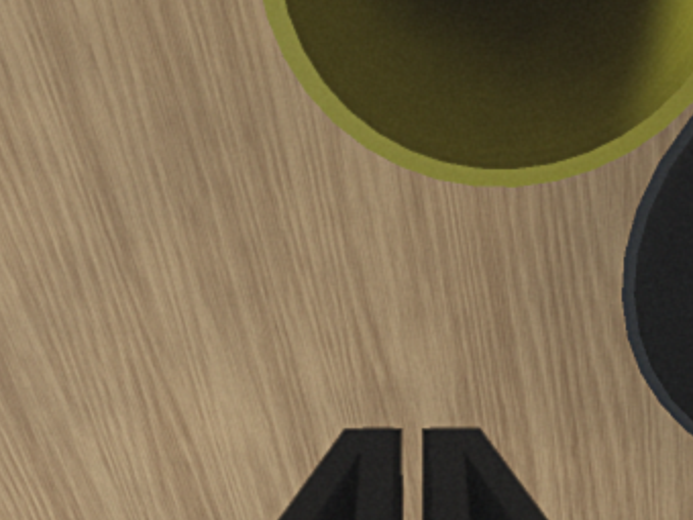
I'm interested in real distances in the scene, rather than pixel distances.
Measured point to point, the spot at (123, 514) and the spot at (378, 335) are 0.107 m apart.
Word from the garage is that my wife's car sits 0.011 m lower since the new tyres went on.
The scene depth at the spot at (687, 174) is 0.241 m.
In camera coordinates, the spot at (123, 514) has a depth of 0.33 m.
